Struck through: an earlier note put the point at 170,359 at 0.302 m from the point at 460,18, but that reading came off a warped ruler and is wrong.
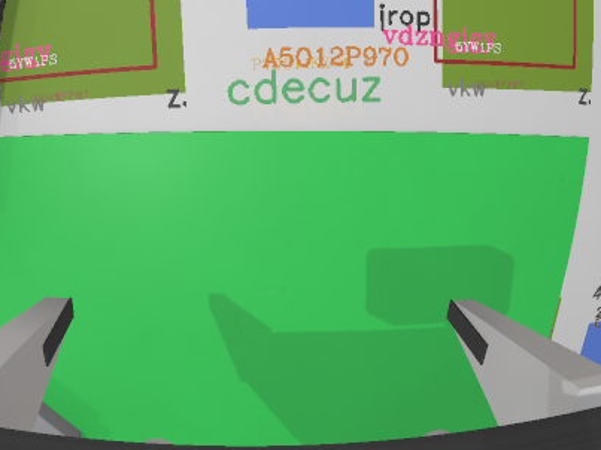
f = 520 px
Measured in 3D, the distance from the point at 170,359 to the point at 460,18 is 0.187 m.
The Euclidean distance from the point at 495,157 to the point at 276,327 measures 0.116 m.
